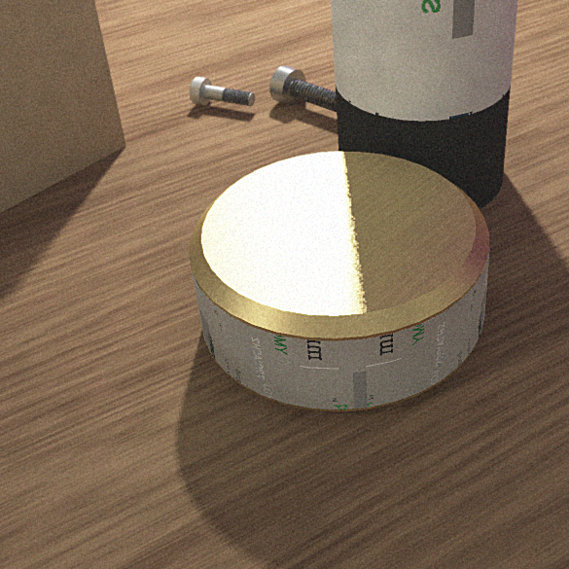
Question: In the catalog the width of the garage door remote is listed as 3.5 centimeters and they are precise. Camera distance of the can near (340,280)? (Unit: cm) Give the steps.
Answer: Physical span ≈ 7.9 cm
Endpoints: (194, 282), (486, 282)
Apparent span = 486 - 194 = 292 px
Focal length ≈ 930 px
Depth = focal length · physical span / apparent span = 930 · 7.9 / 292 = 25.2 cm
